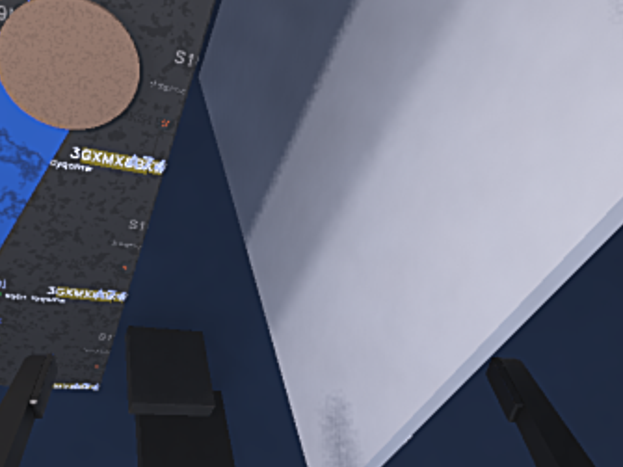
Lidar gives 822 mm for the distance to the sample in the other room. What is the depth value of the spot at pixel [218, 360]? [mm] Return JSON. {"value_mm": 2176}
